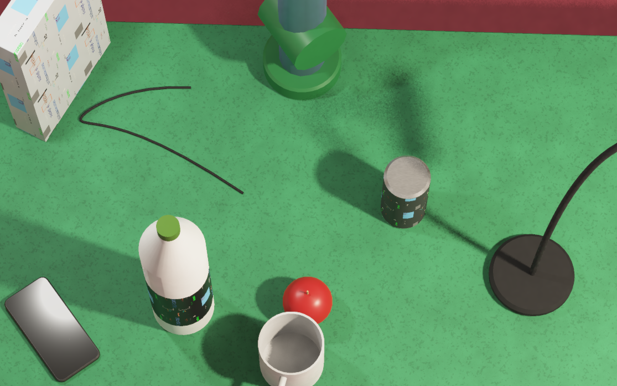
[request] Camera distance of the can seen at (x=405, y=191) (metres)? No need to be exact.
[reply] 2.5m.
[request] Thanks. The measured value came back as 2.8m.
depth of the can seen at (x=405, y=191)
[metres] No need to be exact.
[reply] 2.8m.
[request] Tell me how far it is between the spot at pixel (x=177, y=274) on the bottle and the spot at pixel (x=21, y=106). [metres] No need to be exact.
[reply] 0.5m.
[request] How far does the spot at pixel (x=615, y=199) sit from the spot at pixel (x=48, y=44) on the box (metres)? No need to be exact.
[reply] 1m.
